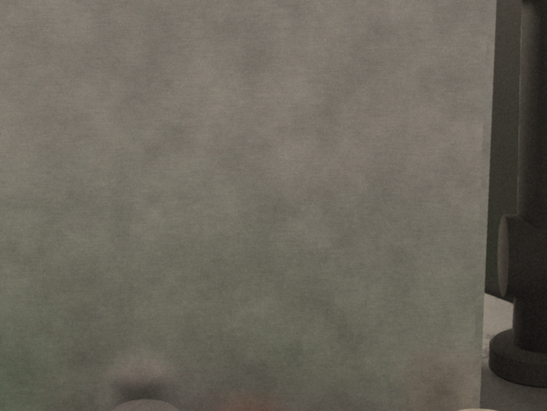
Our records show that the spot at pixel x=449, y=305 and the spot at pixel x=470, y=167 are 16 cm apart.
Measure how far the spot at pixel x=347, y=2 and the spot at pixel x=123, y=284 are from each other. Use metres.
0.39
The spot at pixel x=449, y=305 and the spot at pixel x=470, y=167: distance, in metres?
0.16
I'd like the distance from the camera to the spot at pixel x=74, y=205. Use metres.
1.66
